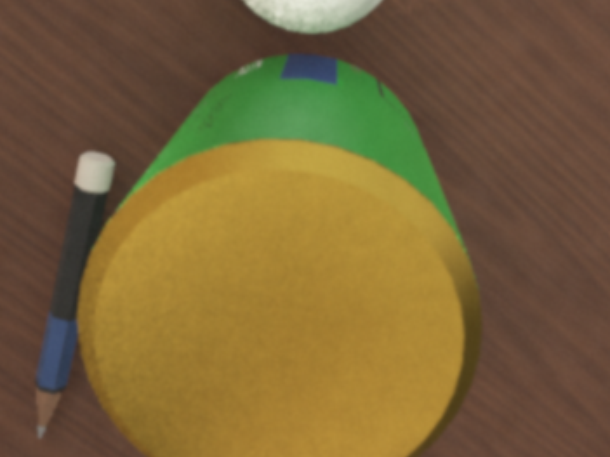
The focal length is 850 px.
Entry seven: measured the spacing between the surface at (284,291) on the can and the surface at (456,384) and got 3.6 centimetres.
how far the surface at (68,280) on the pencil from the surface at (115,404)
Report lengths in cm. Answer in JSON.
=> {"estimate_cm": 11}
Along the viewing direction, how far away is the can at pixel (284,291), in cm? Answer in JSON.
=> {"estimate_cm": 14.7}
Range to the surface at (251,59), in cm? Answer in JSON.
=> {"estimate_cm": 24.3}
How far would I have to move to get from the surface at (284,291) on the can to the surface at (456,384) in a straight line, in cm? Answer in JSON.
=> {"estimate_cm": 3.6}
